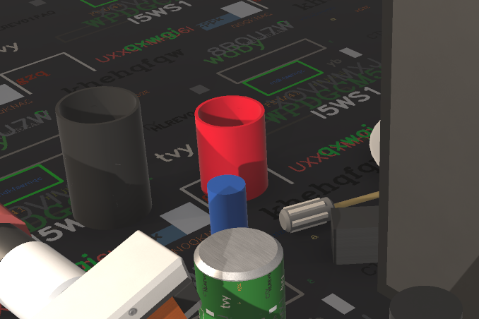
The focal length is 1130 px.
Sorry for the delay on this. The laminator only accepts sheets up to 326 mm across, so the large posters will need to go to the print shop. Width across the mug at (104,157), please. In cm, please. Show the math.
Depth ≈ 104.7 cm
Opposite edges: (64, 164), (145, 151)
Span in pixels = √((145 − 64)² + (164 − 151)²) = 82 px
True span = depth × span in pixels ÷ focal length = 104.7 × 82 ÷ 1130 = 7.6 cm
